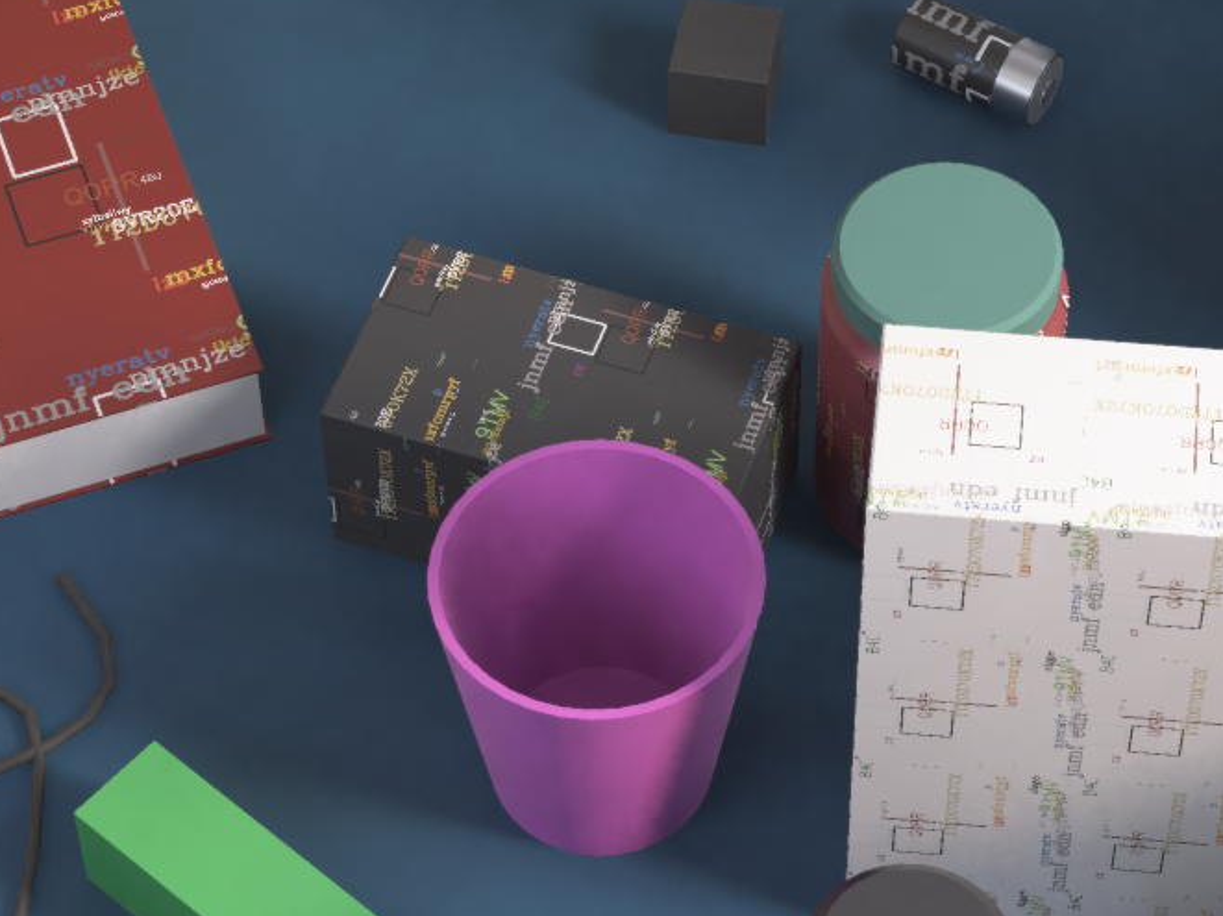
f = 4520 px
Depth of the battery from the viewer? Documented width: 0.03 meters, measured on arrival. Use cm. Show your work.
Physical size = 3.0 cm, as given
Opposite edges: (961, 95), (994, 22)
Size in the image = √((994 − 961)² + (95 − 22)²) = 80 px
Depth = focal length × physical size ÷ size in the image = 4520 × 3.0 ÷ 80 = 169.5 cm
